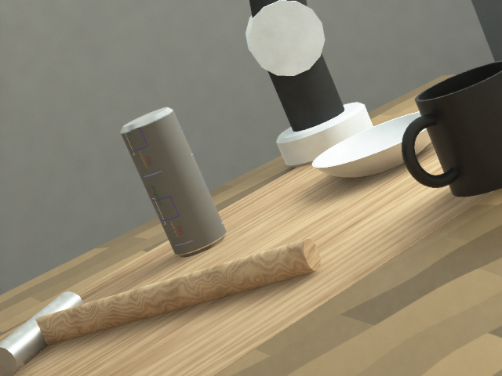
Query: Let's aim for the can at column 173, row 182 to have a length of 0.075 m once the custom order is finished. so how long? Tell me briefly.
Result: The overall length of the can at column 173, row 182 works out to 0.137 m.
